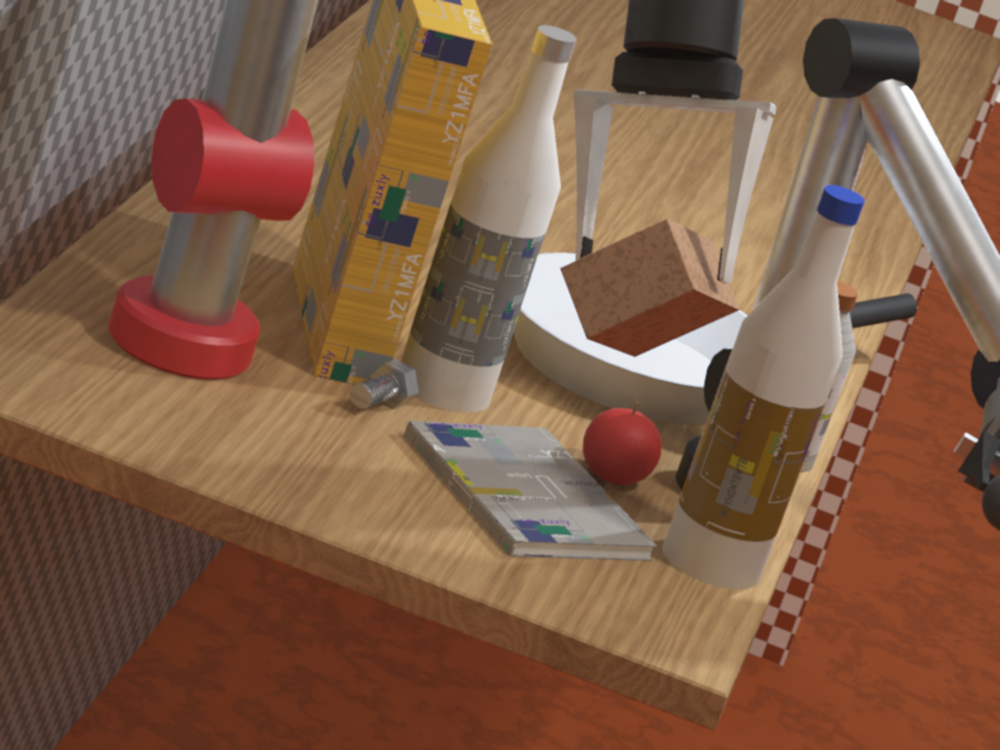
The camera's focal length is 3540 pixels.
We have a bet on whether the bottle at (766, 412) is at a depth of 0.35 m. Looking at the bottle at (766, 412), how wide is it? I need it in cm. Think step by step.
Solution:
Distance from the camera: about 253.3 cm
Edges: (725, 367), (824, 403)
Size in the image = sqrt((824 - 725)^2 + (403 - 367)^2) = 105 px
Physical size = distance from the camera * size in the image / focal length = 253.3 * 105 / 3540 = 7.5 cm
